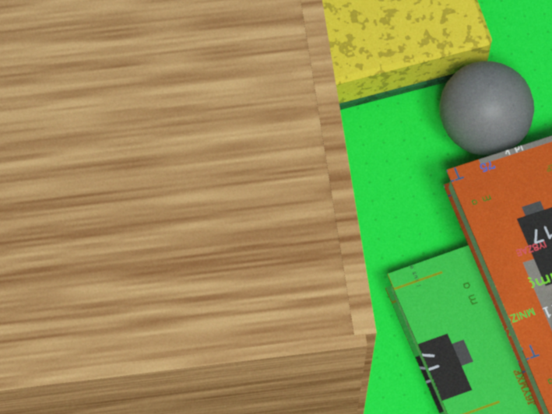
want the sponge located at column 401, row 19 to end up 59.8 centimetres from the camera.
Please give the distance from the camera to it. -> 118.3 centimetres
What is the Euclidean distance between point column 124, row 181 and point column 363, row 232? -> 33.7 centimetres
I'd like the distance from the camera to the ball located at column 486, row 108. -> 115.8 centimetres
